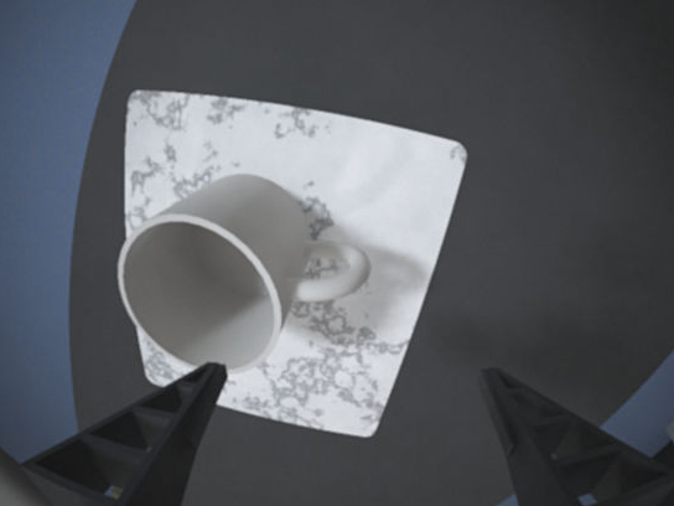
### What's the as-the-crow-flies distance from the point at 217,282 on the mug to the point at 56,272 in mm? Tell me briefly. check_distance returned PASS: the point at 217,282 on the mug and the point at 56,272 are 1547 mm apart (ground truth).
1547 mm

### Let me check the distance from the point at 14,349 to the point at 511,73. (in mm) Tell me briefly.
Straight line: 2691 mm.

